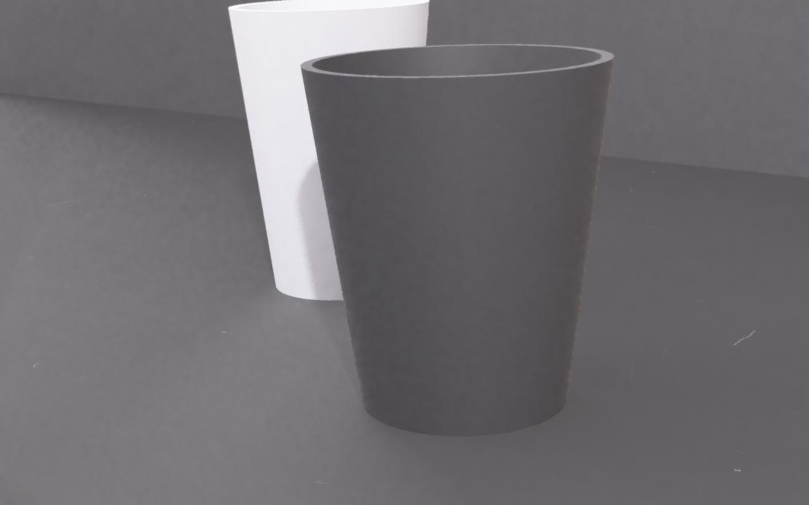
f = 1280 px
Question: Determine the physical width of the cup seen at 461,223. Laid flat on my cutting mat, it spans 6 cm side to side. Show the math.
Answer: Real span = 6.0 cm (from the question)
So the width is 6.0 cm.
